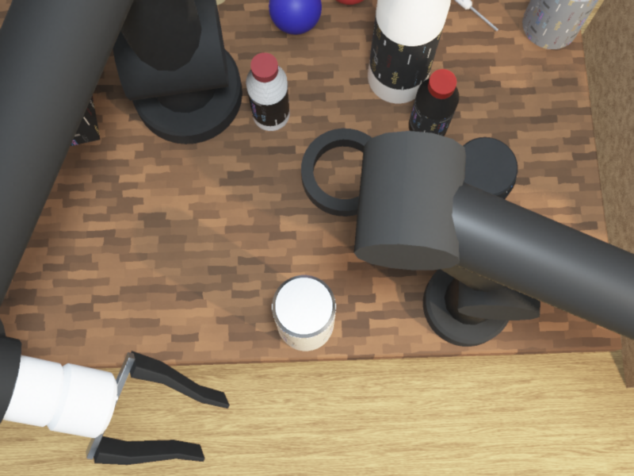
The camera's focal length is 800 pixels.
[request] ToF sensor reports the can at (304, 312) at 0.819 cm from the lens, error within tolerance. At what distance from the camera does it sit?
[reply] About 0.819 m, going by the photo. Is 0.819 cm a typo?
